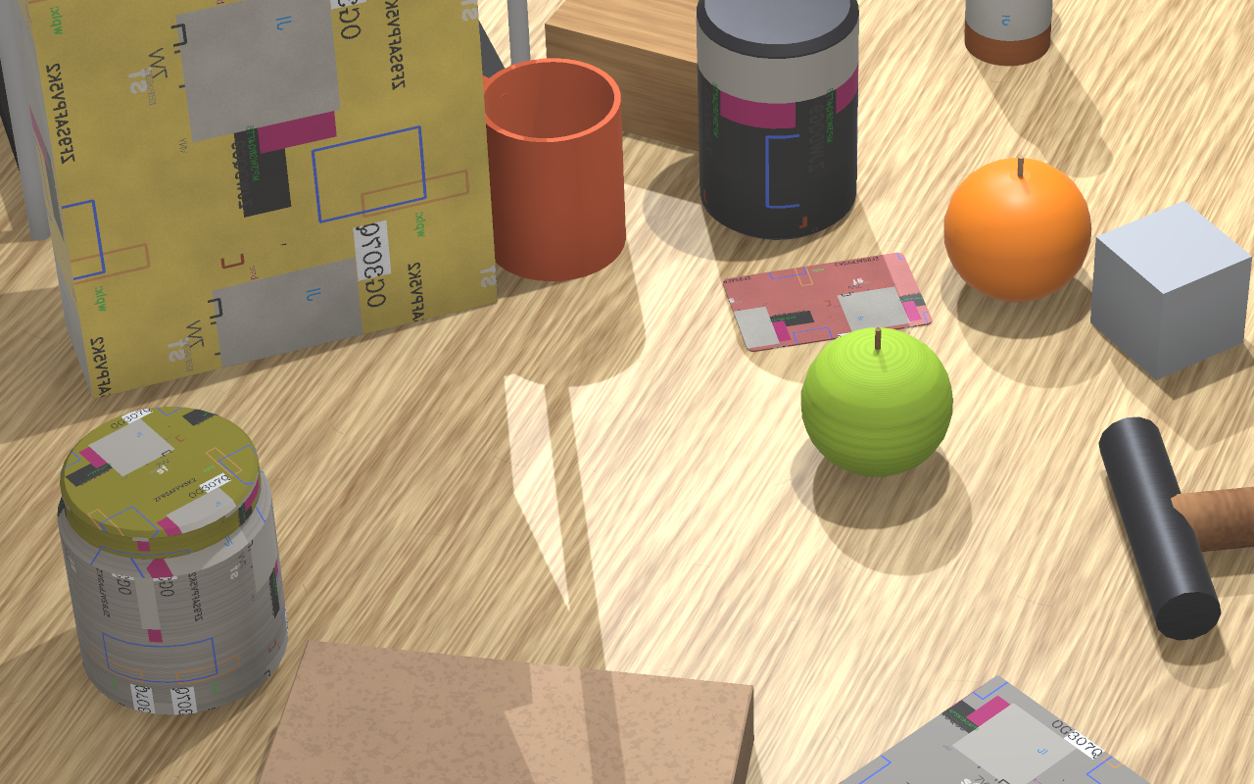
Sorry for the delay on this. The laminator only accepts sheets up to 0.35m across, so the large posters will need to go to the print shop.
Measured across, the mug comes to 0.06m.
